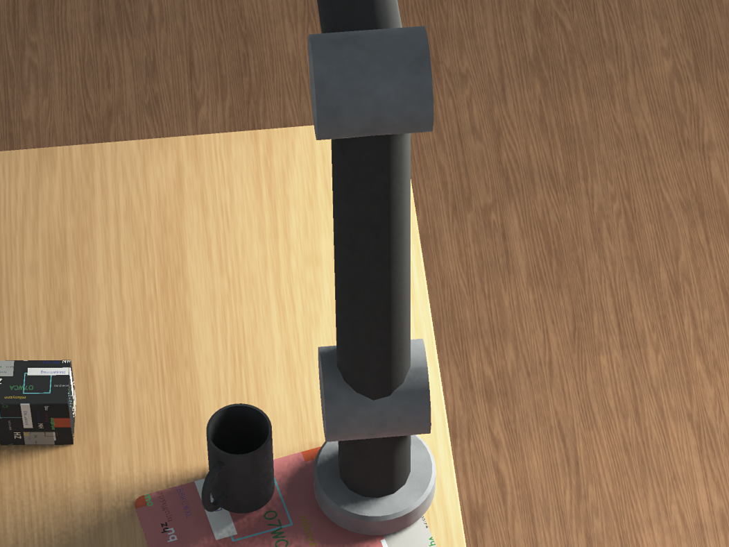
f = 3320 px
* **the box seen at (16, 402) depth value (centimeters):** 368
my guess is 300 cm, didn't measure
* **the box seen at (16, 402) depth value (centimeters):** 368
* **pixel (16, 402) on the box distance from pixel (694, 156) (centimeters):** 166
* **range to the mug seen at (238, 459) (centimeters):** 360
